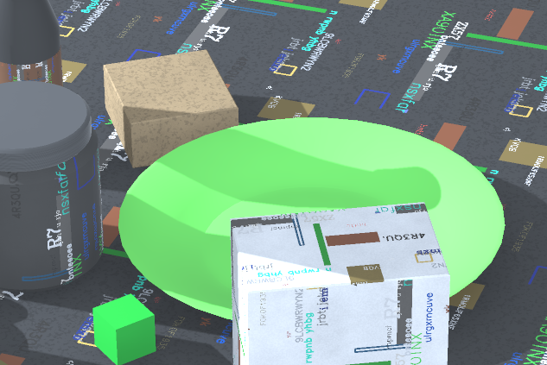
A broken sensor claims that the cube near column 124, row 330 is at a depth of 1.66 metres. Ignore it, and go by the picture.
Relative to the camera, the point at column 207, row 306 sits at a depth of 1.46 metres.
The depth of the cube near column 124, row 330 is 1.45 metres.
